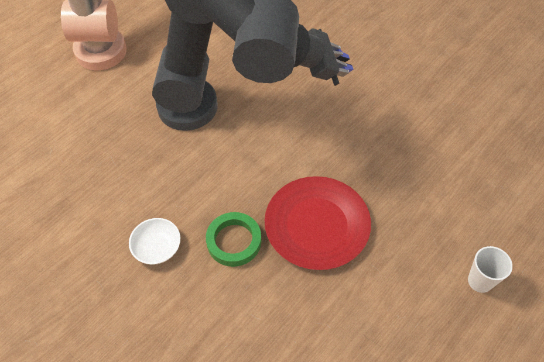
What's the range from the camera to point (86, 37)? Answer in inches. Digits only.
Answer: 53.8
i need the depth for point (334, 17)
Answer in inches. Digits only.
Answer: 60.2
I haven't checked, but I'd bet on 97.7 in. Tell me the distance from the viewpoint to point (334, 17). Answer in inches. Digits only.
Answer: 60.2
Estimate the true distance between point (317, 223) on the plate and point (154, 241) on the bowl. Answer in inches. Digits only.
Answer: 13
